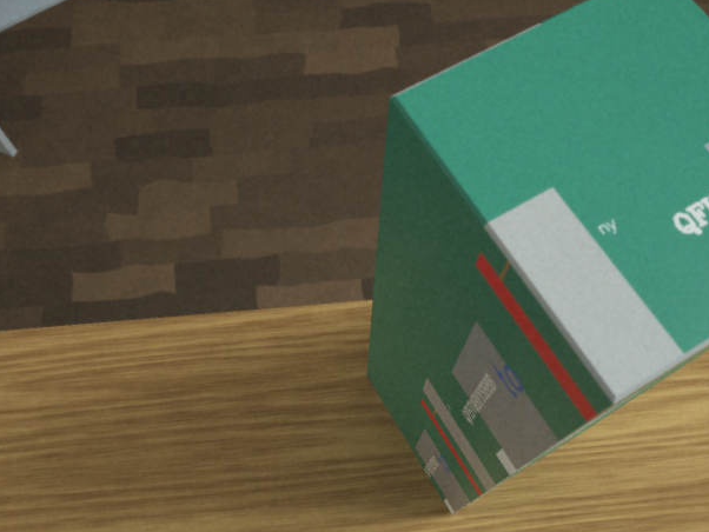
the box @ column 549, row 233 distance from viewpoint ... 13 cm.
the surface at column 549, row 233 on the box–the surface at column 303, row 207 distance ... 125 cm.
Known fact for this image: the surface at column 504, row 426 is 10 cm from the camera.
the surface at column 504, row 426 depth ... 10 cm.
